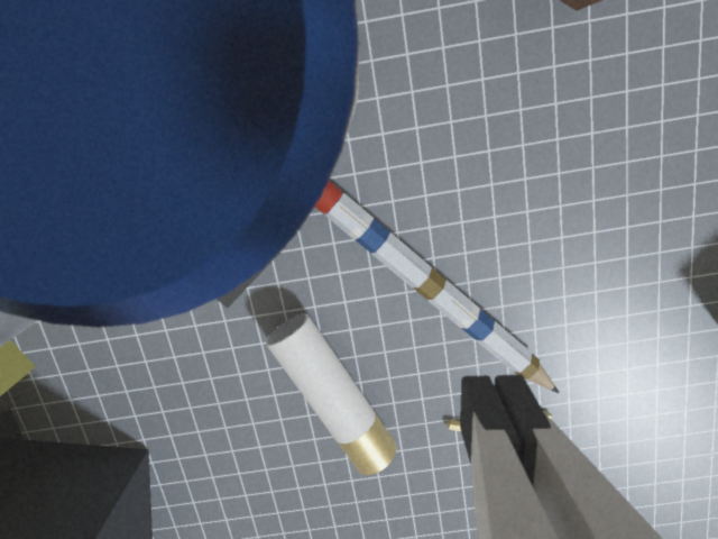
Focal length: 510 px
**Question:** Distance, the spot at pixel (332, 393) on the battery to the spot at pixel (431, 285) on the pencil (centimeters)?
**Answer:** about 5.2 centimetres

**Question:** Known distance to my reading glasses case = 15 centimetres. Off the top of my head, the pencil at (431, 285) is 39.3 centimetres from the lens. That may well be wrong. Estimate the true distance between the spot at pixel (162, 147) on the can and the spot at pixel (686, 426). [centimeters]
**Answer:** about 23.6 centimetres

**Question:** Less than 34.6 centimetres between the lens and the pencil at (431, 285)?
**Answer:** yes

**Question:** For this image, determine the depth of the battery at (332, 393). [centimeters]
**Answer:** about 18.3 centimetres

